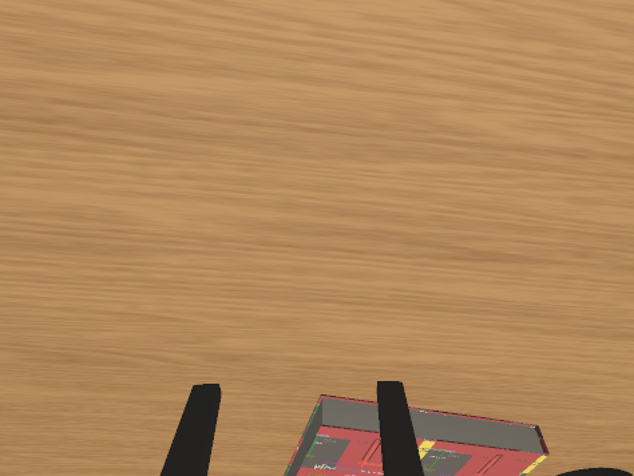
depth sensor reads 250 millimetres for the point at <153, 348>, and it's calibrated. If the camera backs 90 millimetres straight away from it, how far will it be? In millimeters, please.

340 millimetres

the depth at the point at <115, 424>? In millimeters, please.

299 millimetres

